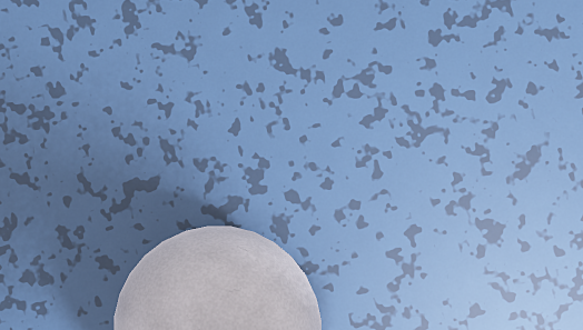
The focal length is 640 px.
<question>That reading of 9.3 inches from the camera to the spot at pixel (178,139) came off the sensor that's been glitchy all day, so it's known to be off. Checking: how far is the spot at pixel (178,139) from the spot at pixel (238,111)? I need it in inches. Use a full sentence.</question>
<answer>Between the spot at pixel (178,139) and the spot at pixel (238,111), the distance is 0.8 inches.</answer>
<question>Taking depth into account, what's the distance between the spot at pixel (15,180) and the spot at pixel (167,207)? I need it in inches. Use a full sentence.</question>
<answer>As the crow flies, the spot at pixel (15,180) to the spot at pixel (167,207) is 2 inches.</answer>
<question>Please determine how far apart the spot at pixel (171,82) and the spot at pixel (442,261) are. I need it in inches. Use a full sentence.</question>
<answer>The spot at pixel (171,82) and the spot at pixel (442,261) are 4.1 inches apart.</answer>
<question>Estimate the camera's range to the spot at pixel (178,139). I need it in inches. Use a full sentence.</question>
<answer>The spot at pixel (178,139) is at a depth of 8 inches.</answer>
